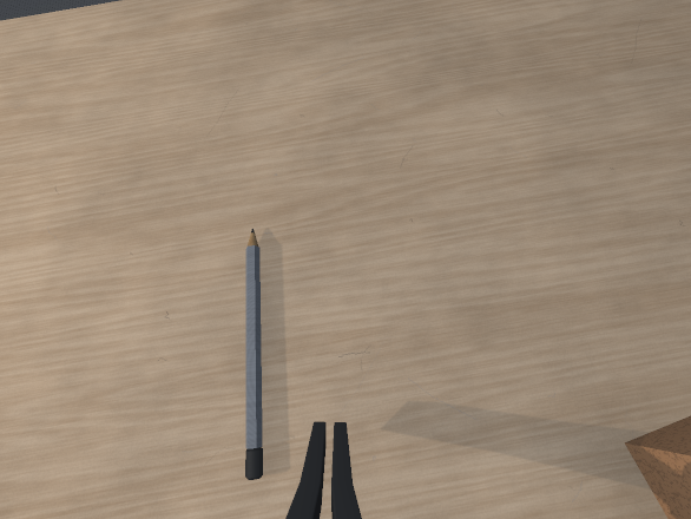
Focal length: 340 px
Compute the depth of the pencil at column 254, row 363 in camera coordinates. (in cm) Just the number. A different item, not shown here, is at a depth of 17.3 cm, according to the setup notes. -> 16.4
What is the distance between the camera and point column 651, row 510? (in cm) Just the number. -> 14.5
